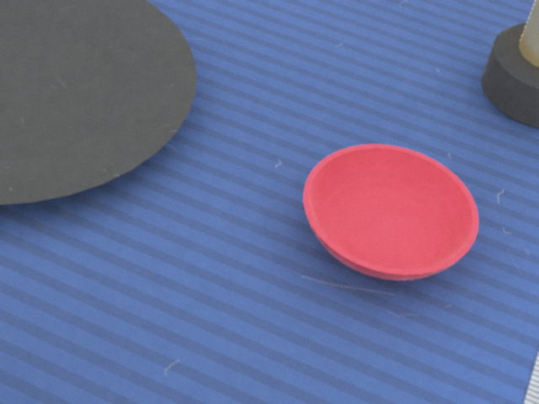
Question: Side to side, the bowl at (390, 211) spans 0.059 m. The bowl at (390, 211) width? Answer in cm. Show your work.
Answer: Real size = 5.9 cm, as given
So the width is 5.9 cm.
